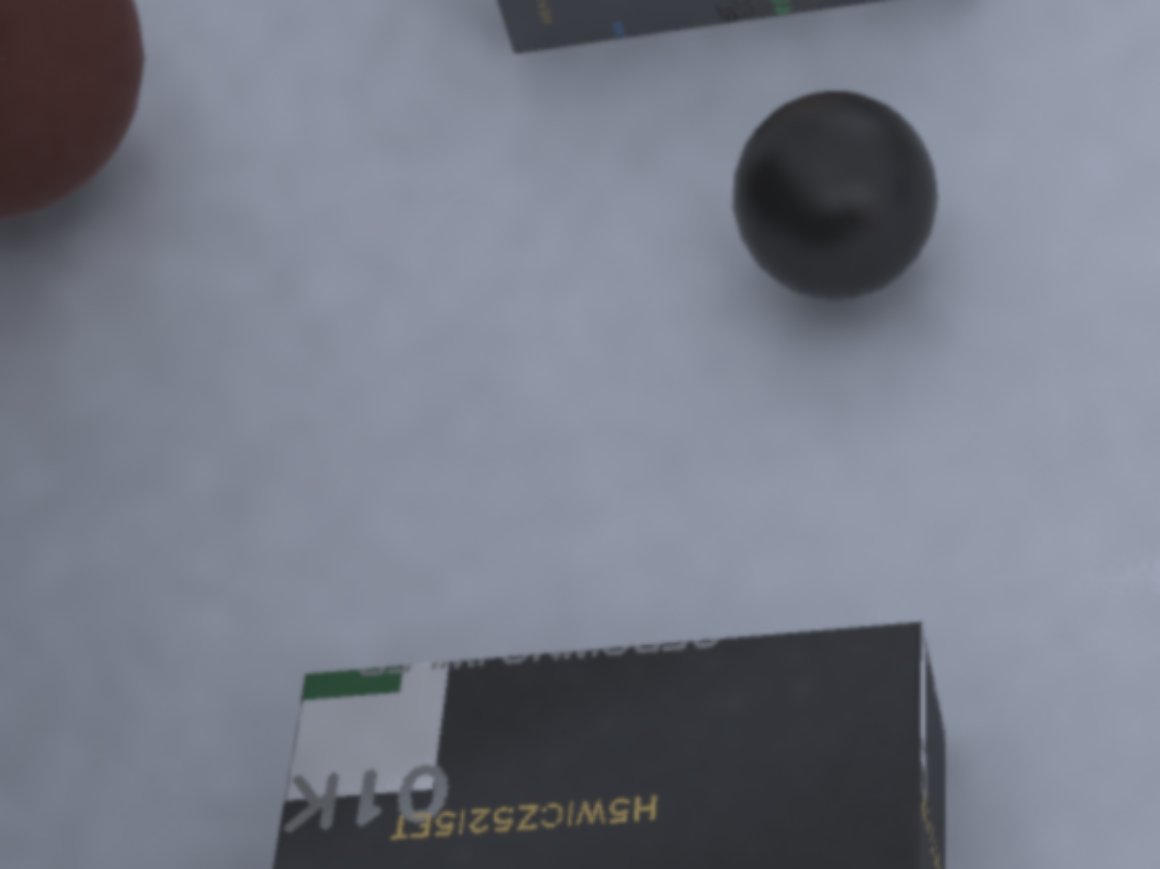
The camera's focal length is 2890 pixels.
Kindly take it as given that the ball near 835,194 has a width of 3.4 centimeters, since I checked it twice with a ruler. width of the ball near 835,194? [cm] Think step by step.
True size ≈ 3.4 cm, as given
So the width is 3.4 cm.
